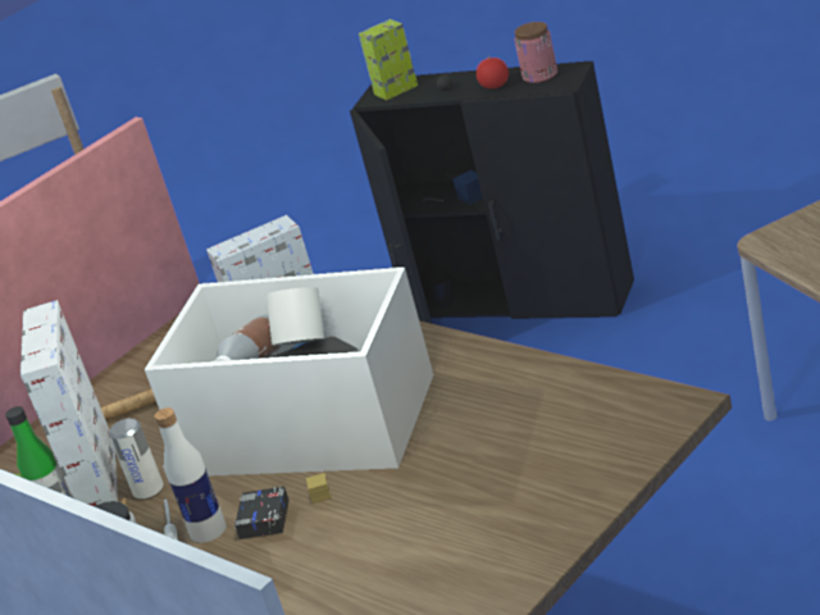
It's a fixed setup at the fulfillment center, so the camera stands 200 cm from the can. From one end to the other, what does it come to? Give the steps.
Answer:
Distance from the camera = 200.0 cm (as stated)
Endpoints: (120, 420), (151, 496)
Span in pixels = √((151 - 120)² + (496 - 420)²) = 82 px
Focal length ≈ 1620 px
Real span = distance from the camera · span in pixels / focal length = 200.0 · 82 / 1620 = 10.1 cm
